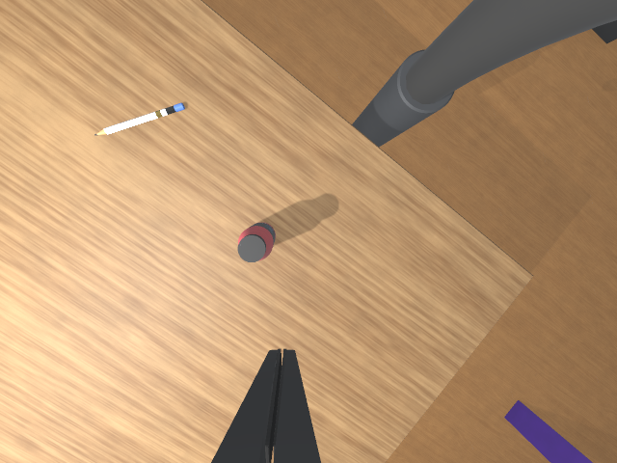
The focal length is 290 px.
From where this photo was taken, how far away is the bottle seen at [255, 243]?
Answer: 31.9 cm
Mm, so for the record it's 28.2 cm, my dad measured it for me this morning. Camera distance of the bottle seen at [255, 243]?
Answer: 28.2 cm
